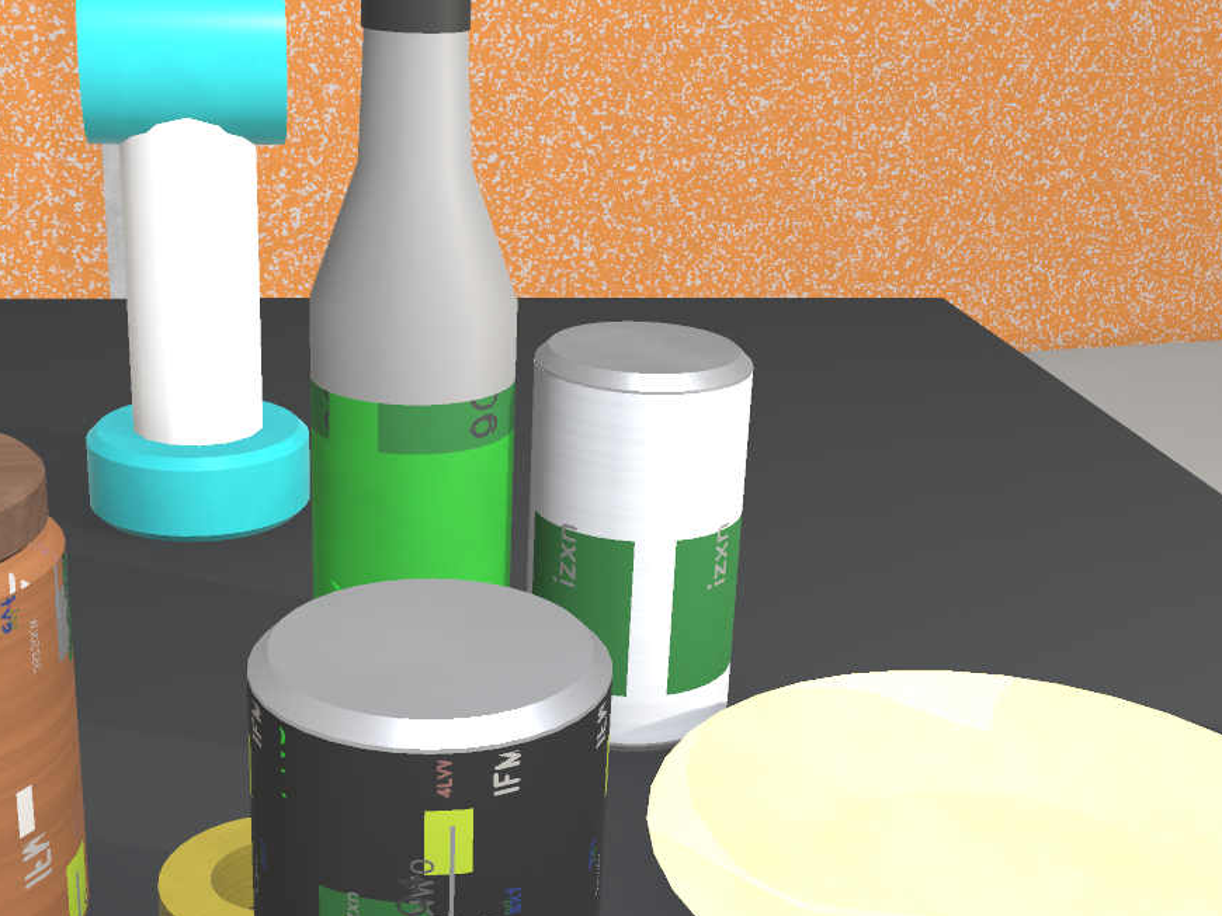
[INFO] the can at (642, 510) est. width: 6.4 centimetres.
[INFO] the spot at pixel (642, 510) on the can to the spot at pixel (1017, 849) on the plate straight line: 14.2 centimetres.
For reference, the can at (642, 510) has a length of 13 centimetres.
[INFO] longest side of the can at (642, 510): 13 centimetres.
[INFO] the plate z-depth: 48.2 centimetres.
